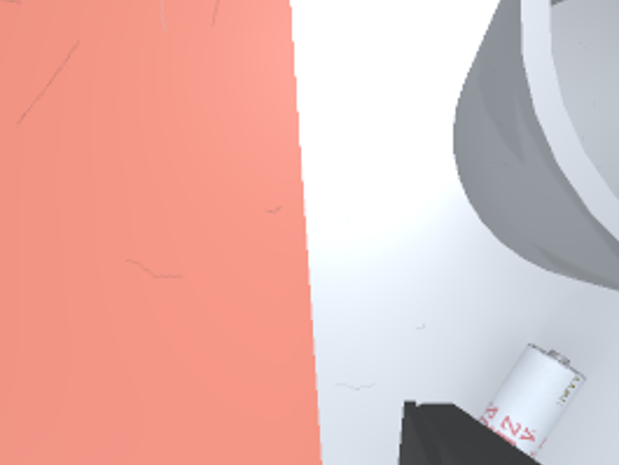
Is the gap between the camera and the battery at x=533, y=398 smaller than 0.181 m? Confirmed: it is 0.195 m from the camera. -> no
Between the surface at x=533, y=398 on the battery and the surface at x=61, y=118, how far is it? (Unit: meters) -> 0.171 m
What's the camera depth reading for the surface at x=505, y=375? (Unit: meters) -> 0.212 m
